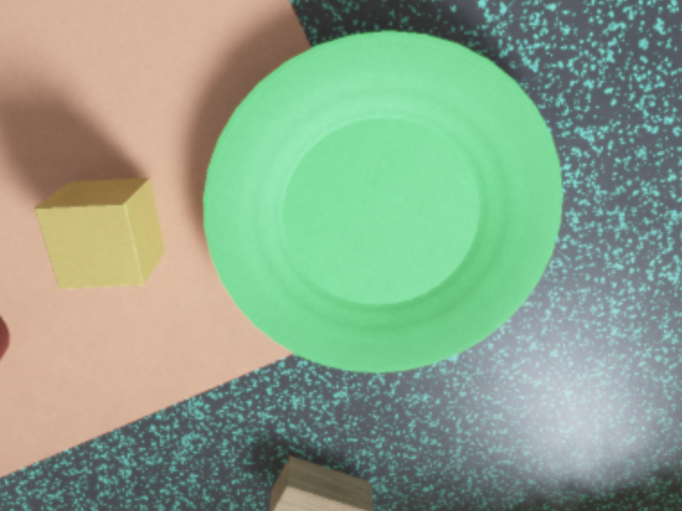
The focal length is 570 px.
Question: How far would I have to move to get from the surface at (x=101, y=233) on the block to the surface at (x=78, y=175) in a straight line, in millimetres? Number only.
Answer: 58

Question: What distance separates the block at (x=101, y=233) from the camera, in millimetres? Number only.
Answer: 304

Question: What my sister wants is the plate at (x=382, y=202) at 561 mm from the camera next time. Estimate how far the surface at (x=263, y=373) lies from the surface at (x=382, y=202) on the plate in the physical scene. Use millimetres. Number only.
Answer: 151

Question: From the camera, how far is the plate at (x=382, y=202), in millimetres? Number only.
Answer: 346

